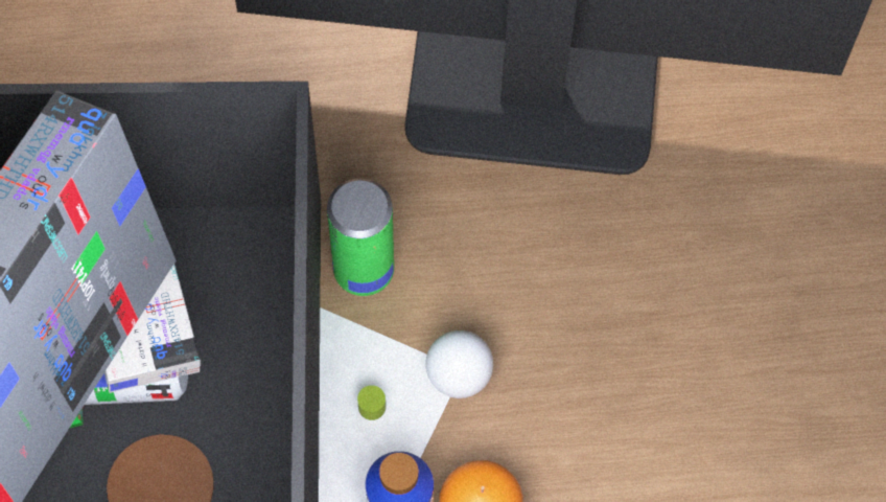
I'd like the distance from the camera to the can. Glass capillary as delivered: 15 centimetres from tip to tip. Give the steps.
Physical size ≈ 5.1 cm
Edges: (330, 238), (393, 235)
Size in pixels = sqrt((393 - 330)^2 + (238 - 235)^2) = 63 px
Focal length ≈ 1980 px
Depth = focal length * physical size / size in pixels = 1980 * 5.1 / 63 = 160.3 cm
